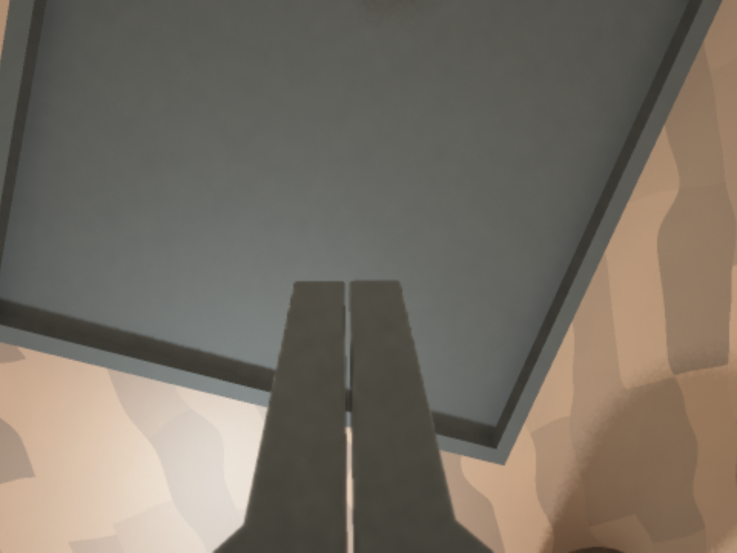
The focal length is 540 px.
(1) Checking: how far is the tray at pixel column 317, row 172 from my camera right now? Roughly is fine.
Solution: The depth is 18 cm.
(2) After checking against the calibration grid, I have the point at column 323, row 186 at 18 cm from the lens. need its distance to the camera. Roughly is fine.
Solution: The camera is 18 cm from the point at column 323, row 186.
